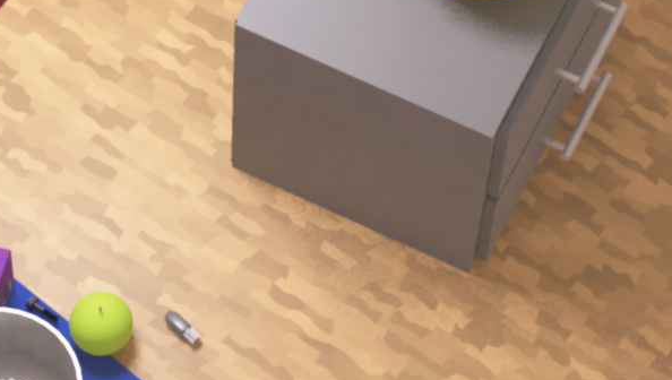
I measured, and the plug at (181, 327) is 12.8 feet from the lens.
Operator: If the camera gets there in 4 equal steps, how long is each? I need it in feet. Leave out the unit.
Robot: 3.2
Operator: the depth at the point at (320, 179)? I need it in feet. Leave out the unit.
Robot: 12.9
